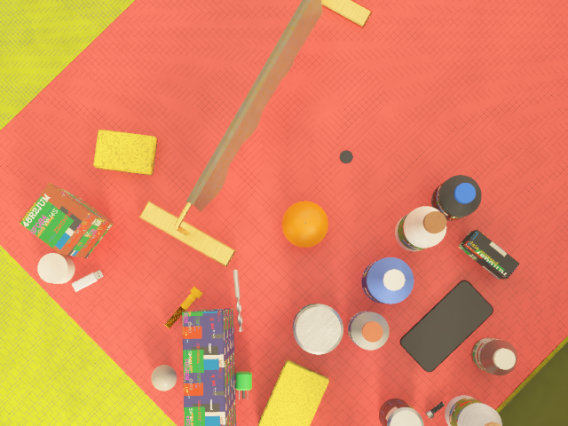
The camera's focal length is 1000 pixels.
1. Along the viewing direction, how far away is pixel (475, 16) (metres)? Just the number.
1.62
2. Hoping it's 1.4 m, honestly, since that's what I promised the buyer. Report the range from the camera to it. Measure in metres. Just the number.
1.62
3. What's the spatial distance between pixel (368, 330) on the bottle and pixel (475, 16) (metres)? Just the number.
0.55
